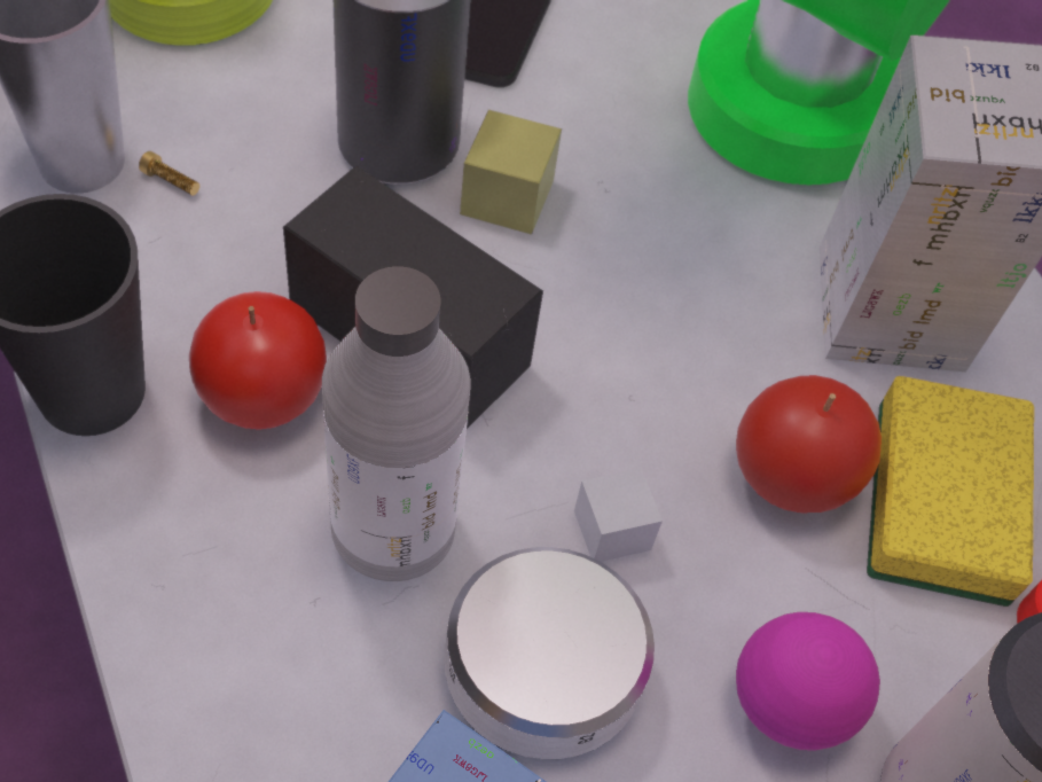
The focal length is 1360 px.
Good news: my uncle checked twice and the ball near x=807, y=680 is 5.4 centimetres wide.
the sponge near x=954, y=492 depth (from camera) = 59.9 centimetres
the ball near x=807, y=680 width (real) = 5.4 centimetres
